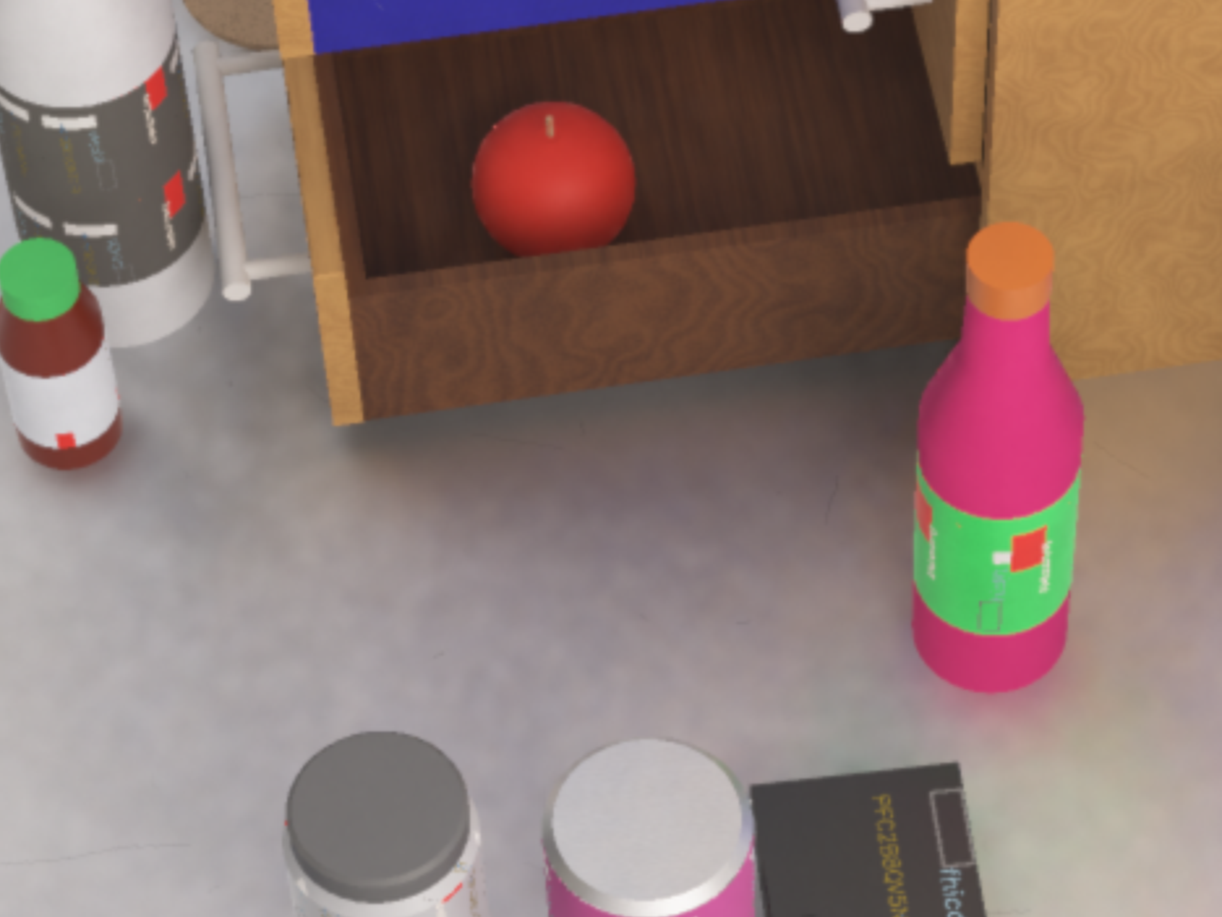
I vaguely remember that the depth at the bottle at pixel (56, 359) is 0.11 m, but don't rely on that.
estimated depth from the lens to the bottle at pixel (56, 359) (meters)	1.81
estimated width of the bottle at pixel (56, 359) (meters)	0.04
